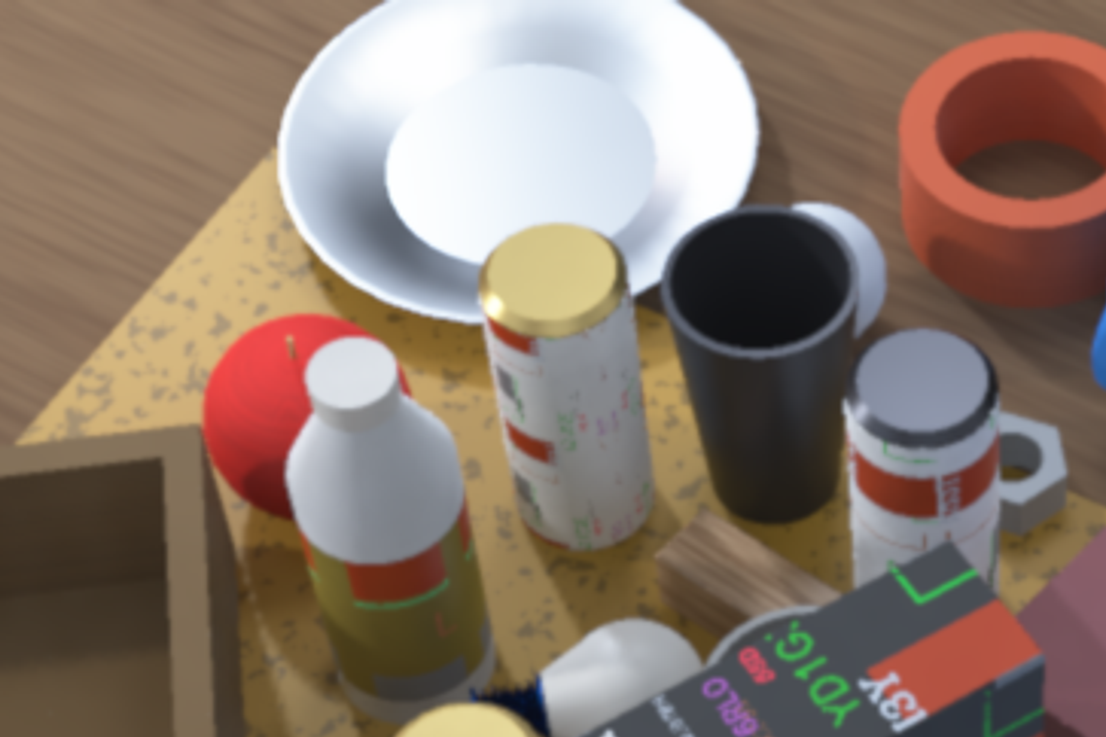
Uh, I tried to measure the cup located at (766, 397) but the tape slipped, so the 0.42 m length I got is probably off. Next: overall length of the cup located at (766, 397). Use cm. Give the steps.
Depth: about 136.6 cm
Edge pixels: (760, 205), (760, 522)
Size in the image = 522 - 205 = 317 px
Focal length: about 3690 px
Actual size = depth * size in the image / focal length = 136.6 * 317 / 3690 = 11.7 cm
